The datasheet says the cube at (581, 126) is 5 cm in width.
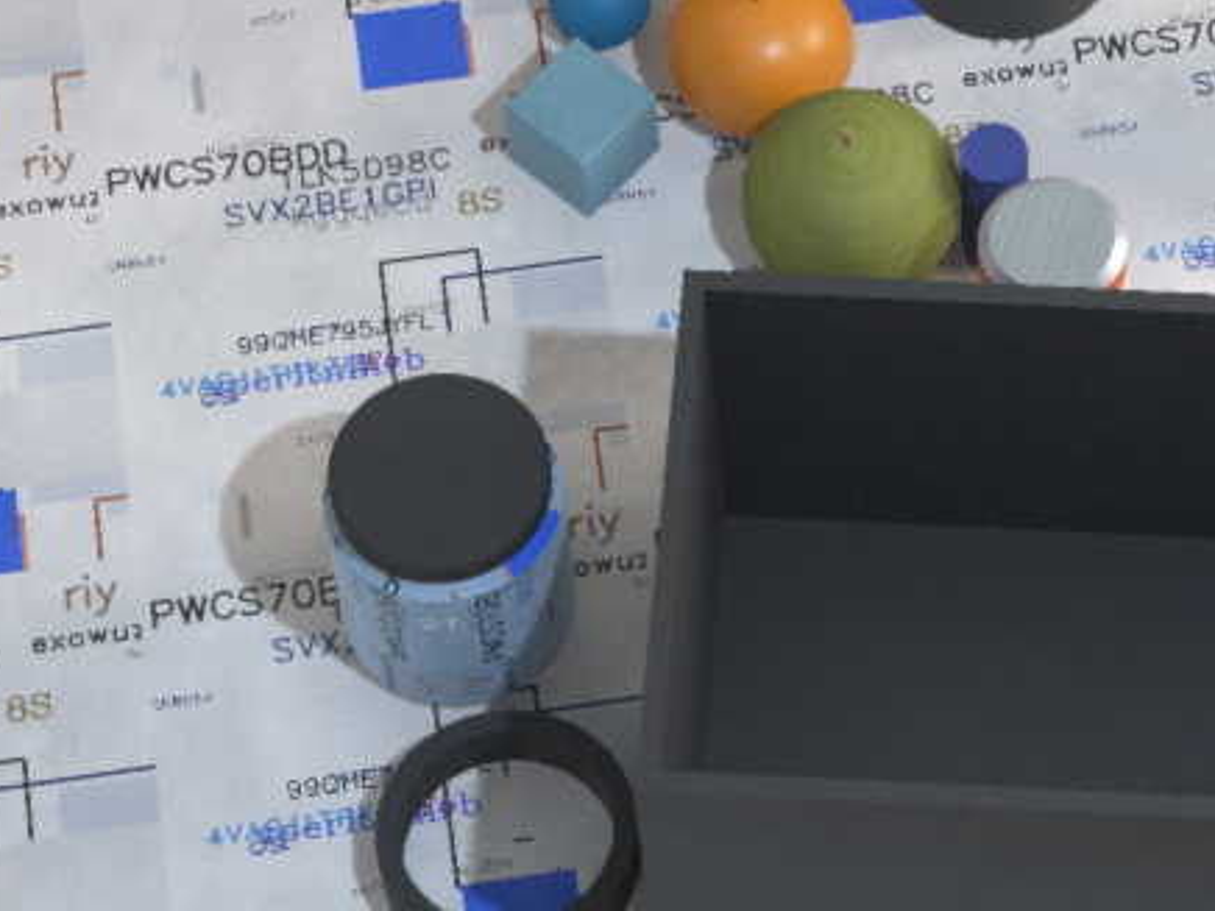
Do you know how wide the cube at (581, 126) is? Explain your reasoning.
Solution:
True size = 5.0 cm (as stated)
Answer: 5.0 cm
